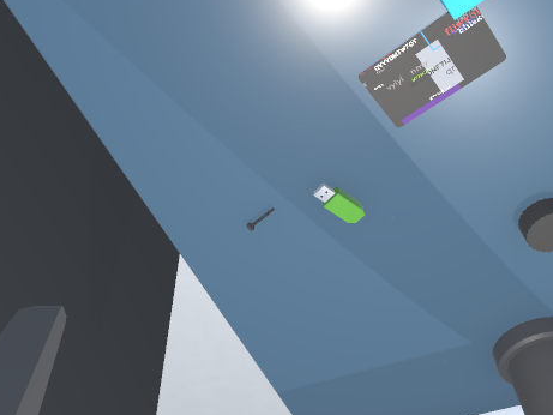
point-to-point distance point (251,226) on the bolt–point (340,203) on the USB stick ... 7.5 cm
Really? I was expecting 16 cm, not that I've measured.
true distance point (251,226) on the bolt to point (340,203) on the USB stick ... 7.5 cm
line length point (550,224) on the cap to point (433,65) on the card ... 17 cm
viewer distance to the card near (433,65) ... 39.4 cm
